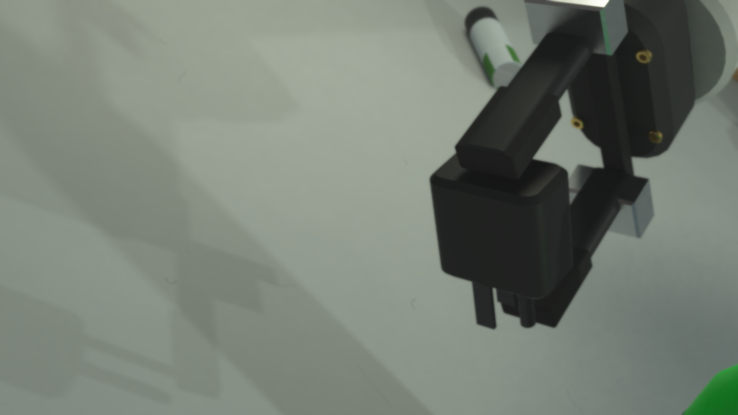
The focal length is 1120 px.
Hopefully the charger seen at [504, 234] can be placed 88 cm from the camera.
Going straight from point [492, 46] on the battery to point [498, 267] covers 38 cm.
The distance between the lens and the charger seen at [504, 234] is 31 cm.
